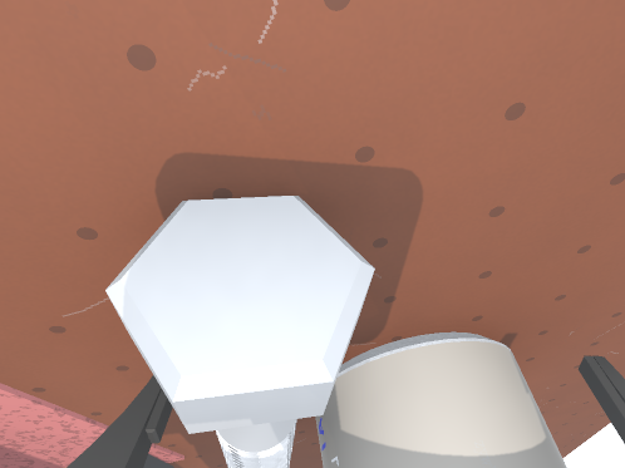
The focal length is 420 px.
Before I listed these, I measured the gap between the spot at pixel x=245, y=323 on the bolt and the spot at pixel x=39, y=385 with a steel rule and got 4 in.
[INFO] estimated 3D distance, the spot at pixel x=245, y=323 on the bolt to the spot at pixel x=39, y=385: 4 in.
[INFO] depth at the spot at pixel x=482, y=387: 5 in.
